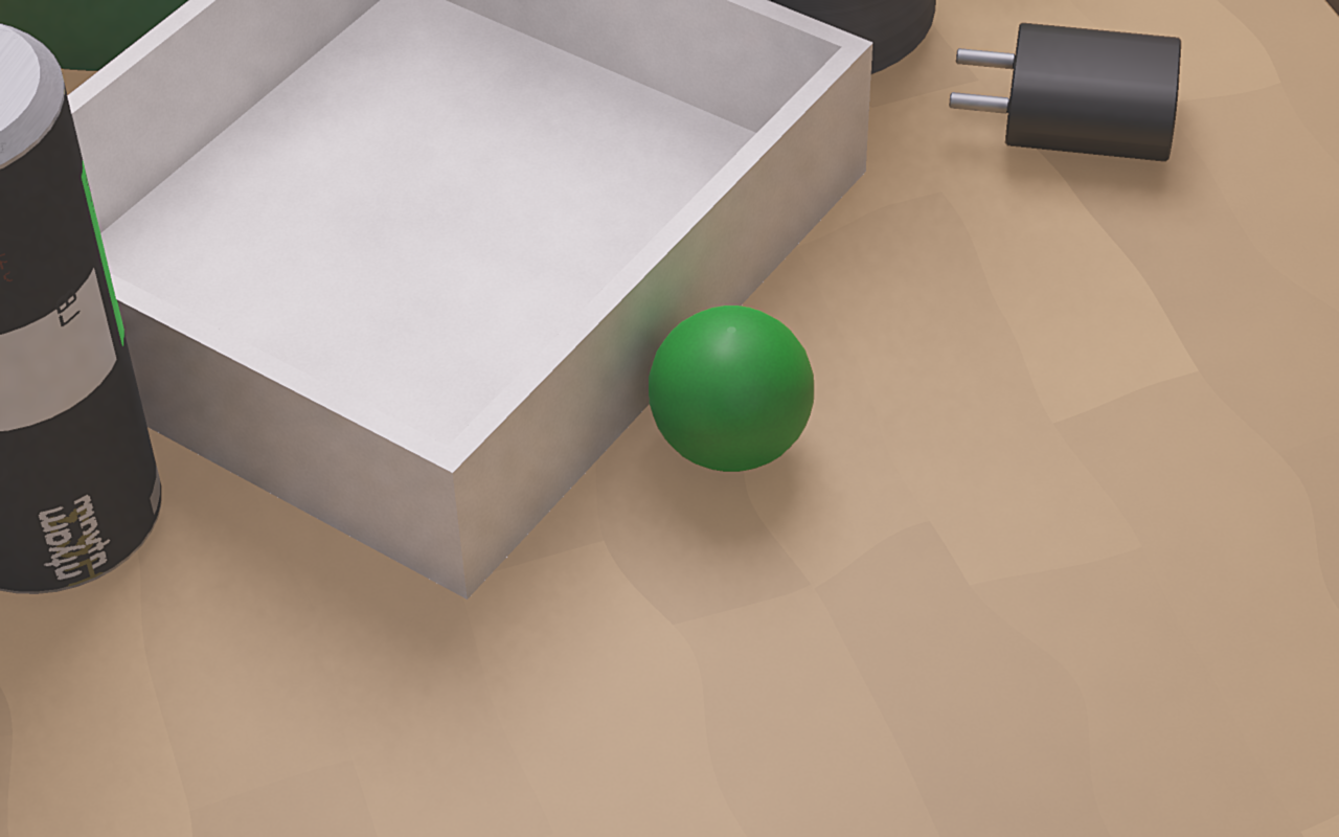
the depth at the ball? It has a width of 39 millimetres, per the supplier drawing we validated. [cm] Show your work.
True span ≈ 3.9 cm (as stated)
Opposite edges: (649, 388), (814, 388)
Span in pixels = 814 - 649 = 165 px
Focal length ≈ 2590 px
Depth = focal length × true span / span in pixels = 2590 × 3.9 / 165 = 61.2 cm
